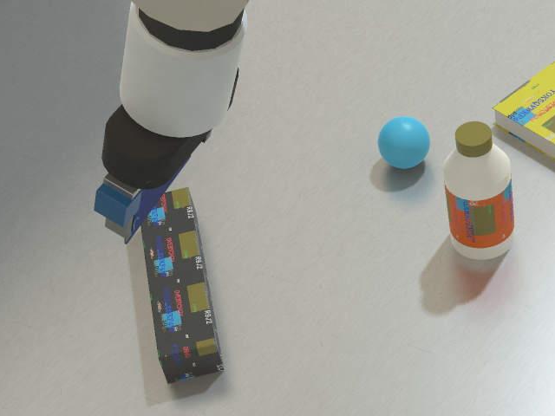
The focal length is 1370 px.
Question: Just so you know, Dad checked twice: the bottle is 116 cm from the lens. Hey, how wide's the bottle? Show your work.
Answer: Distance from the camera ≈ 116.0 cm (as stated)
Edge pixels: (445, 193), (511, 187)
Span in pixels = √((511 − 445)² + (193 − 187)²) = 66 px
Real span = distance from the camera × span in pixels / focal length = 116.0 × 66 / 1370 = 5.6 cm
